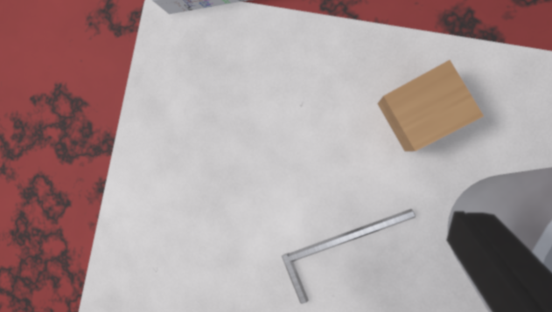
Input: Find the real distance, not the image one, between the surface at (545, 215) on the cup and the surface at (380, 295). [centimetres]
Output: 12.7
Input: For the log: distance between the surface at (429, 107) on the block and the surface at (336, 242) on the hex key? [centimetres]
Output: 8.2
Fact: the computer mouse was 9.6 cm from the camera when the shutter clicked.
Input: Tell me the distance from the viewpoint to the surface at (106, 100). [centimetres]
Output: 24.3
